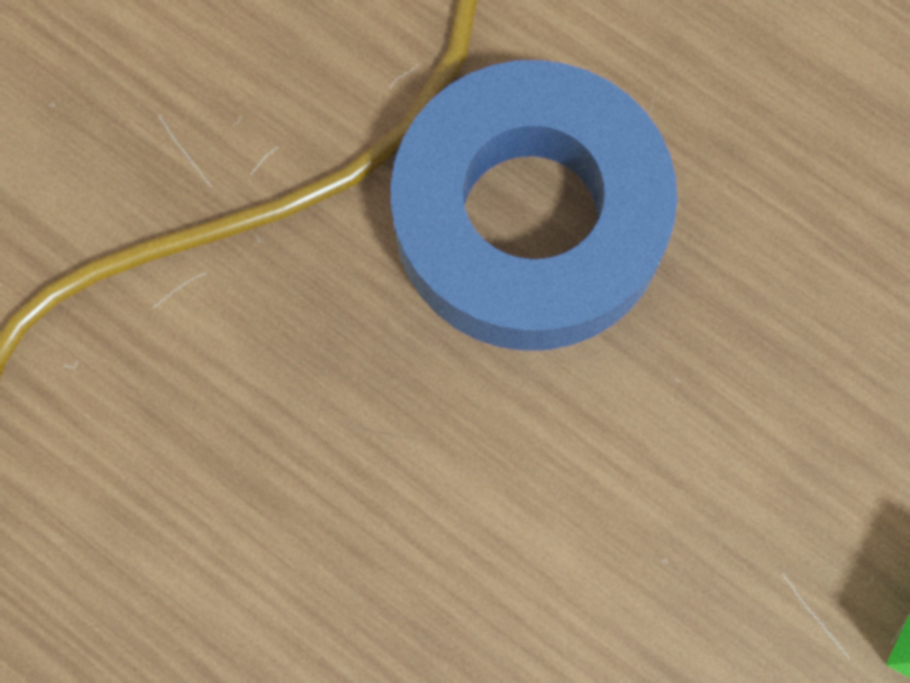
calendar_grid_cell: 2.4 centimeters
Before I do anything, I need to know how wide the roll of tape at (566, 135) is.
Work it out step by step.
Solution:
Depth: about 31.8 cm
Endpoints: (391, 205), (676, 205)
Size in pixels = 676 - 391 = 285 px
Focal length: about 1410 px
Actual size = depth * size in pixels / focal length = 31.8 * 285 / 1410 = 6.4 cm
